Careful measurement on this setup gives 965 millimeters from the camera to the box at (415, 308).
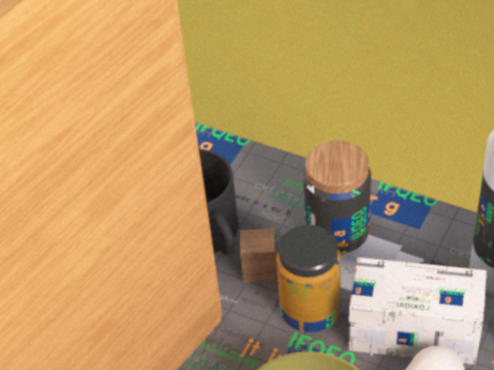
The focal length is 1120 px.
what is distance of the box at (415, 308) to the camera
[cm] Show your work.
Distance = 96.5 cm (as stated)
No estimate is needed, so the answer is 96.5 cm.
